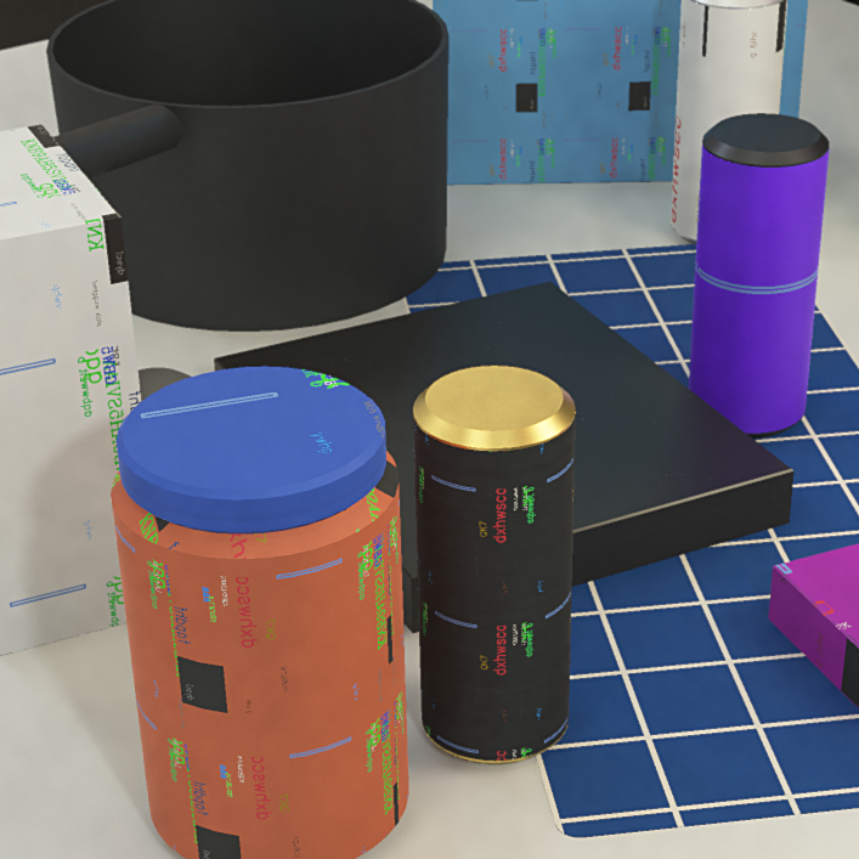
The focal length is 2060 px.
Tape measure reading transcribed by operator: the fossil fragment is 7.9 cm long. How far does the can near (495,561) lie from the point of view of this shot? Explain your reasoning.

True size ≈ 13.9 cm
Endpoints: (494, 366), (494, 763)
Apparent size = 763 - 366 = 397 px
Distance = focal length * true size / apparent size = 2060 * 13.9 / 397 = 72.1 cm
